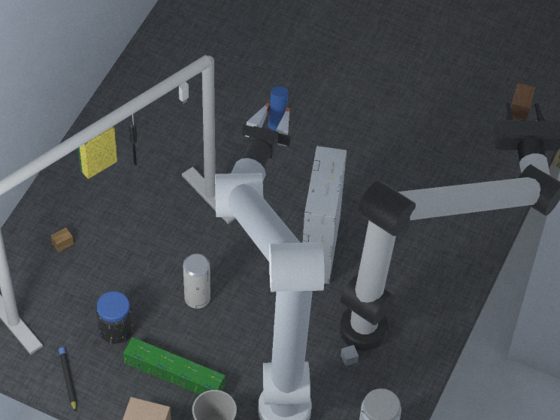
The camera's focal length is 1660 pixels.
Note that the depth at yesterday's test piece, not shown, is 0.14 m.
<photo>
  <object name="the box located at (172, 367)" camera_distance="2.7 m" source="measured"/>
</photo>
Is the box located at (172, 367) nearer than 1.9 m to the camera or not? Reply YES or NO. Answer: NO
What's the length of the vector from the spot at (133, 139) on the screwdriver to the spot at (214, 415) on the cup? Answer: Approx. 0.47 m
